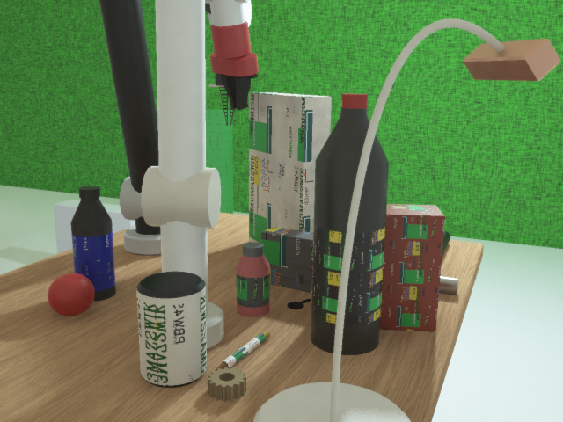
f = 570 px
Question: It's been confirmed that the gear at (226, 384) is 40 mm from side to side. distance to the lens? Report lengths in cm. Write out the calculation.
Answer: Physical size = 4.0 cm (as stated)
Endpoints: (208, 384), (245, 384)
Apparent size = 245 - 208 = 37 px
Depth = focal length × physical size / apparent size = 570 × 4.0 / 37 = 61.6 cm
